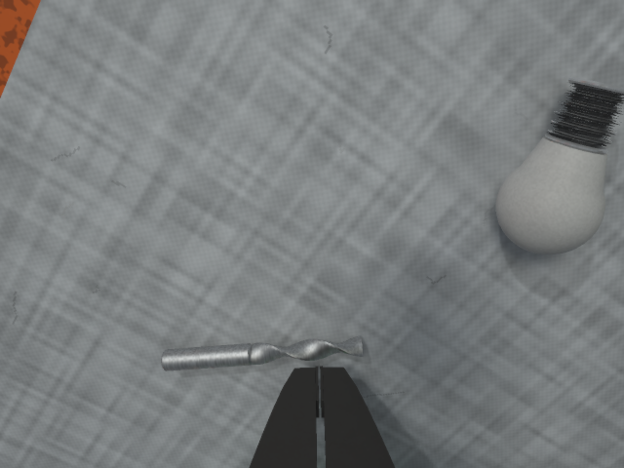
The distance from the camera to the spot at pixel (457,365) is 179mm.
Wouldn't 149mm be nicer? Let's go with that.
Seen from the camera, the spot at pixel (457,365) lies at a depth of 179mm.
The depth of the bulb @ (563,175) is 124mm.
